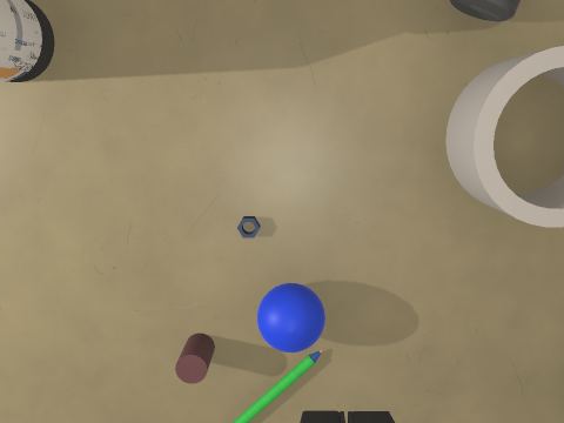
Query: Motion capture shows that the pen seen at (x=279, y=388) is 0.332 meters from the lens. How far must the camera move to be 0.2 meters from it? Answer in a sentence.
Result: That comes to 0.132 meters.
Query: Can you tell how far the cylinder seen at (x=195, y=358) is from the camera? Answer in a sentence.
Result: The depth of the cylinder seen at (x=195, y=358) is 0.303 meters.
